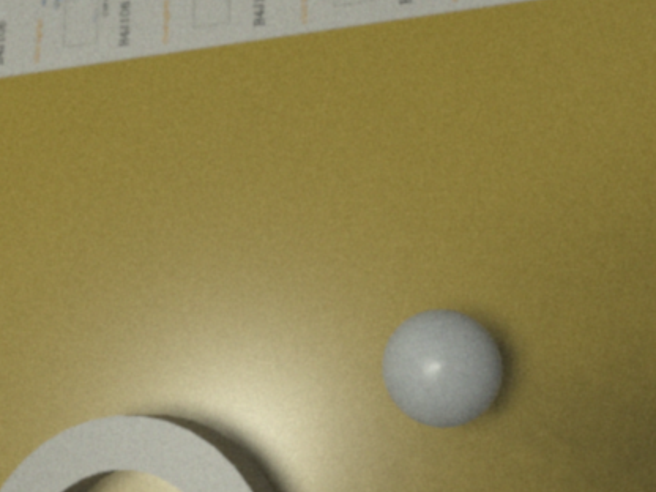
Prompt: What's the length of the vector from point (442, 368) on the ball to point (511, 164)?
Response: 96 mm.

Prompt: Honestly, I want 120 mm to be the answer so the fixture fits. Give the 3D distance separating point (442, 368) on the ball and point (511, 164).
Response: 96 mm.

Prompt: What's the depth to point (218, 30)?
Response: 1043 mm.

